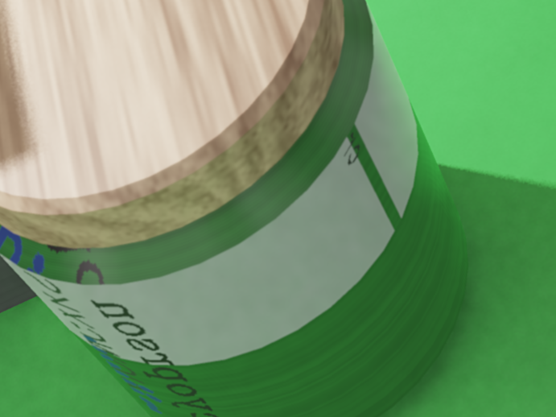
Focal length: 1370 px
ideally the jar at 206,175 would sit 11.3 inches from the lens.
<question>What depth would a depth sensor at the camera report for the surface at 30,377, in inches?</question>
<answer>13.6</answer>
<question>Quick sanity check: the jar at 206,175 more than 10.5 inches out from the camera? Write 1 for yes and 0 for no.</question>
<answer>0</answer>
